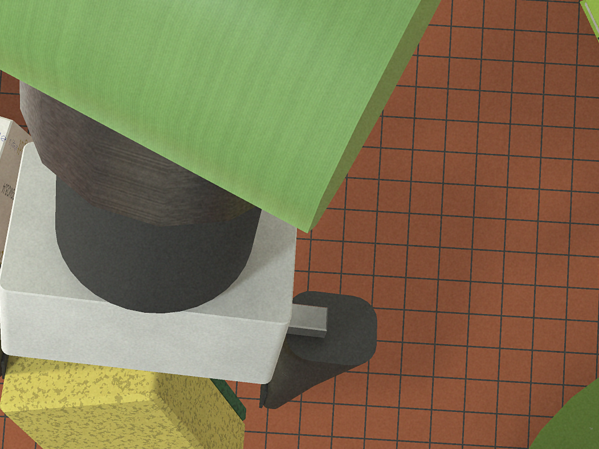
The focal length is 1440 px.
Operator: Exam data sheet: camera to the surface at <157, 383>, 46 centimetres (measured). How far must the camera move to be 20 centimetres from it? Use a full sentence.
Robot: That would be 26 centimetres.
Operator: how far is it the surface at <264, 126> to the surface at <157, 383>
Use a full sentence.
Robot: In the real scene, the surface at <264, 126> and the surface at <157, 383> are separated by 21.3 centimetres, point to point.
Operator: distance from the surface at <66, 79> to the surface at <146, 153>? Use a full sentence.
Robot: The distance from the surface at <66, 79> to the surface at <146, 153> is 3.5 centimetres.
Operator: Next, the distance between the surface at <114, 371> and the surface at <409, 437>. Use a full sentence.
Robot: The 3D distance between the surface at <114, 371> and the surface at <409, 437> comes to 21.2 centimetres.
